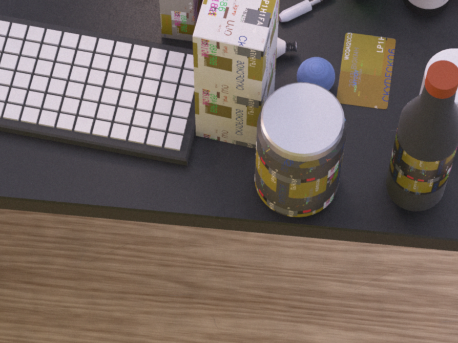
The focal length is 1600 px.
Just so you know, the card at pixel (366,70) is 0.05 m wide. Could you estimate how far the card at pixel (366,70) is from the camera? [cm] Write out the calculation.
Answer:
Real size = 5.0 cm (as stated)
Edge pixels: (340, 67), (391, 74)
Size in the image = √((391 - 340)² + (74 - 67)²) = 51 px
Distance from the camera = focal length × real size / size in the image = 1600 × 5.0 / 51 = 156.9 cm
